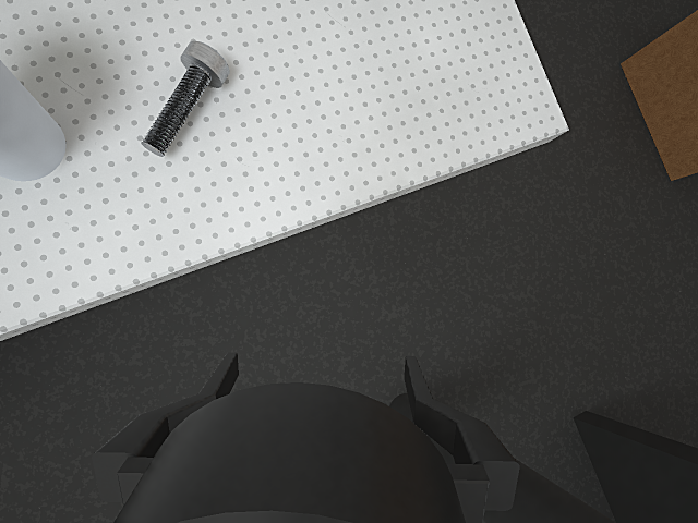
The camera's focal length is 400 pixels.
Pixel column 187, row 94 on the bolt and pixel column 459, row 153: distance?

20.5 cm

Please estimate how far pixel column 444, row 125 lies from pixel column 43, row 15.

29.6 cm

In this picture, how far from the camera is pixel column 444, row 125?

32.3 cm

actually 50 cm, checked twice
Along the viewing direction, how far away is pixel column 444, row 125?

50 cm

